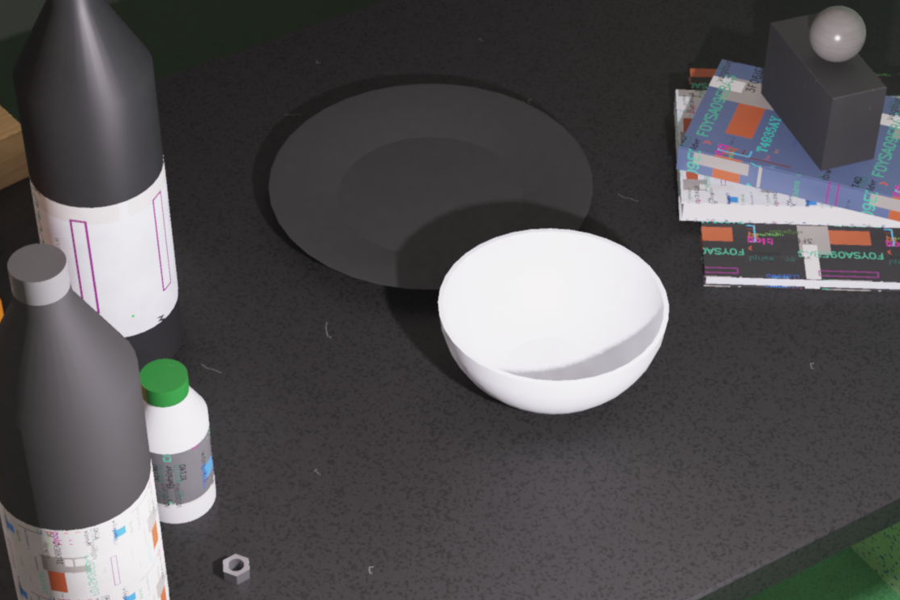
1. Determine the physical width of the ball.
Something like 1.5 inches.
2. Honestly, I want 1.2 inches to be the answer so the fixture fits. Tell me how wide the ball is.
Maybe 1.5 inches.
